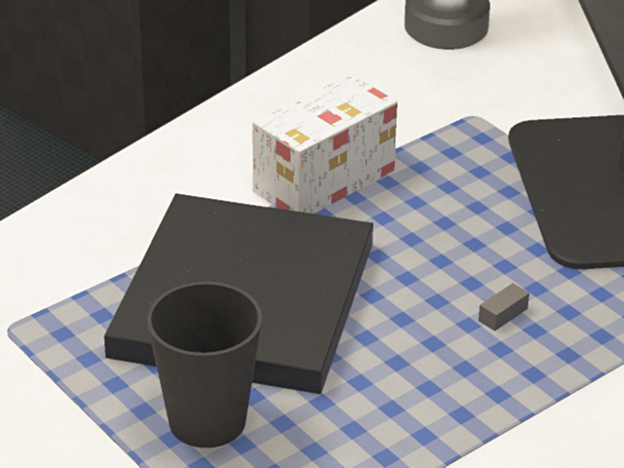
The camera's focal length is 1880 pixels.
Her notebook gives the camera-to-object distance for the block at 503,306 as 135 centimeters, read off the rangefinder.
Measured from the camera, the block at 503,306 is 135 centimeters away.
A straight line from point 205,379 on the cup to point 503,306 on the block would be 26 centimeters long.
